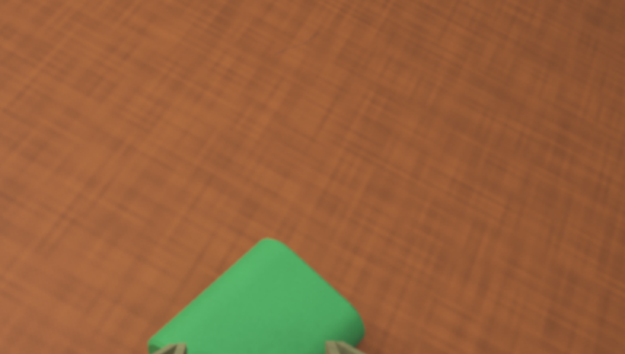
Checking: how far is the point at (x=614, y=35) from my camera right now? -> Approx. 32.2 cm.
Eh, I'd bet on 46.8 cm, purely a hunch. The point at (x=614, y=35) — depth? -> Approx. 32.2 cm.
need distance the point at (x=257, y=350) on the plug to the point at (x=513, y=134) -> Approx. 14.1 cm.
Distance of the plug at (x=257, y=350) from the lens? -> Approx. 18 cm.
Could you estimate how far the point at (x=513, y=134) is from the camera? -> Approx. 27.4 cm.
